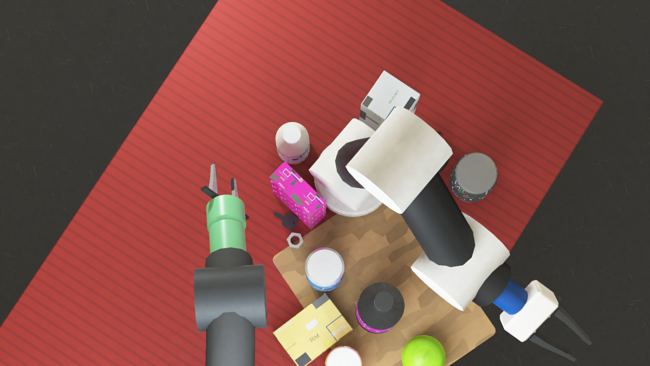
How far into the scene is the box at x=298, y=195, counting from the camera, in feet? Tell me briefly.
8.1 ft, roughly.
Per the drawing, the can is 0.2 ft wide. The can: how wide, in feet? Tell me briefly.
0.2 ft wide.
